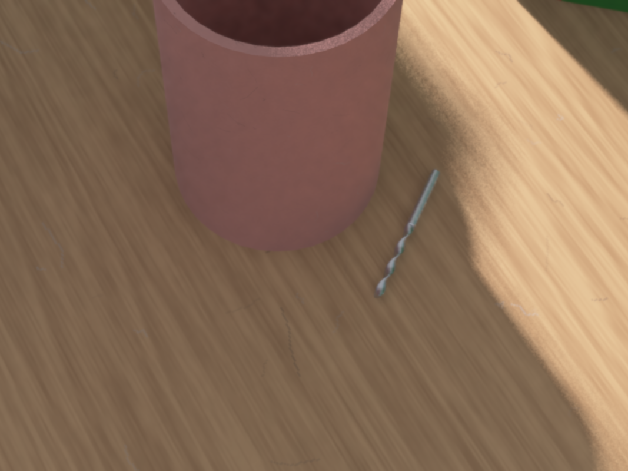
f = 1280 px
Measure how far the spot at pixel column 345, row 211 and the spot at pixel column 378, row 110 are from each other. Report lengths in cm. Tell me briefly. Just about 4.5 centimetres.
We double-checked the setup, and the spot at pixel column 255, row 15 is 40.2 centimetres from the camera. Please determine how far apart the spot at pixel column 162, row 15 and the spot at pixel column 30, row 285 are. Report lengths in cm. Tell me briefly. Straight line: 11.1 centimetres.
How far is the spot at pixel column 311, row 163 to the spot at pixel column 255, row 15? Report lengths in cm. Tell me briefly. 6.5 centimetres
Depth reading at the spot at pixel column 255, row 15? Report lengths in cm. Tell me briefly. 40.2 centimetres, going by the figure you gave.
